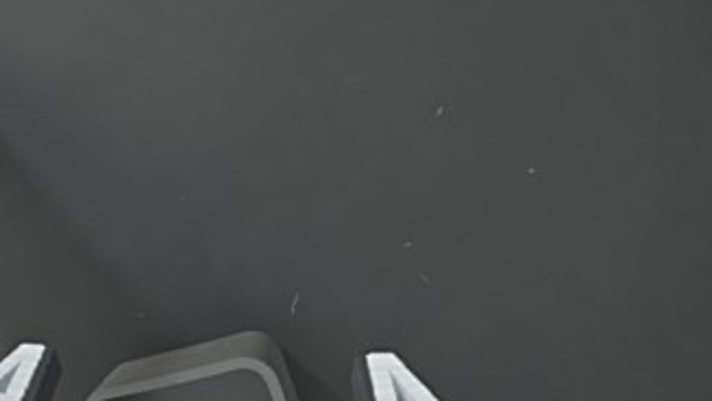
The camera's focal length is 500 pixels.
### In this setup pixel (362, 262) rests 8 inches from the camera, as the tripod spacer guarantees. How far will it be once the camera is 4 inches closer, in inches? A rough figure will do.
4 inches

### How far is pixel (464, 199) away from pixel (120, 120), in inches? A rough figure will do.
about 6 inches

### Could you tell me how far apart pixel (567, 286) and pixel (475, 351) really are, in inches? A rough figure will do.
about 2 inches

